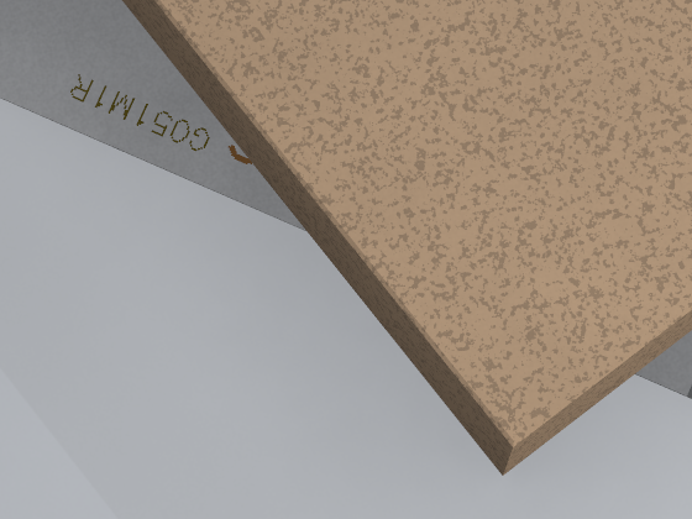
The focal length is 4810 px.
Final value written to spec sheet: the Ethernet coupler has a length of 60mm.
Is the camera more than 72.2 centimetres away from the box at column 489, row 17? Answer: yes
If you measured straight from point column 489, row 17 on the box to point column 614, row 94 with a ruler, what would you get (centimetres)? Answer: 3 centimetres
